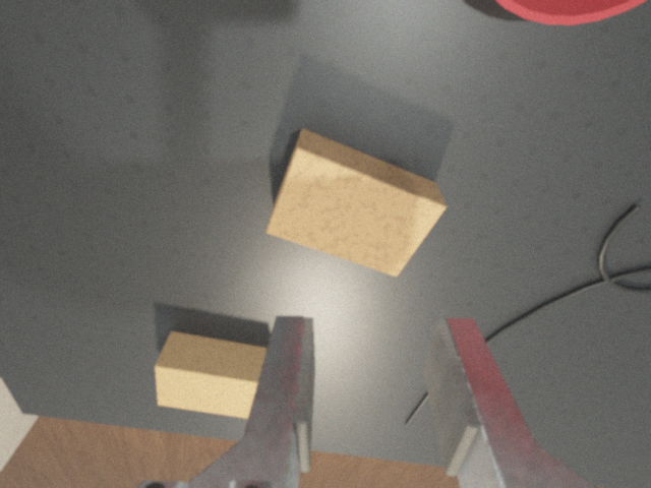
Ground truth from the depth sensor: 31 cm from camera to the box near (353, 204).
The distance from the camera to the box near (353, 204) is 31 cm.
